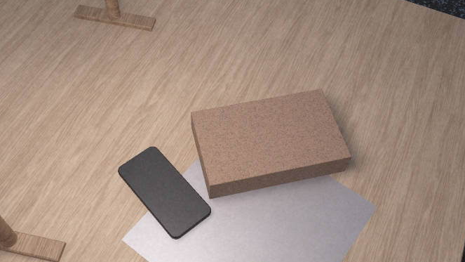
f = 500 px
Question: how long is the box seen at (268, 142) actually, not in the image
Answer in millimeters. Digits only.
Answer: 233

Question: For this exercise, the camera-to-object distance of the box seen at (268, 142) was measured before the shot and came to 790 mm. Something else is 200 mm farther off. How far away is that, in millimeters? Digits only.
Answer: 990

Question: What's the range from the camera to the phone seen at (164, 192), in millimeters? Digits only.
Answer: 781

